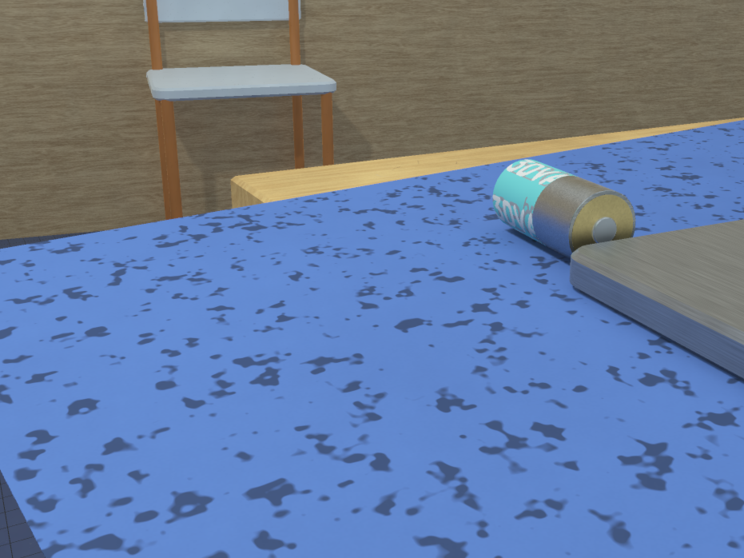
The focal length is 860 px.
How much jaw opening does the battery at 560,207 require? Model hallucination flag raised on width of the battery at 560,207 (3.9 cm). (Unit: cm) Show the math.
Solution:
Distance from the camera ≈ 28.2 cm
Edges: (549, 247), (576, 177)
Size in pixels = √((576 − 549)² + (247 − 177)²) = 75 px
Physical size = distance from the camera × size in pixels ÷ focal length = 28.2 × 75 ÷ 860 = 2.5 cm
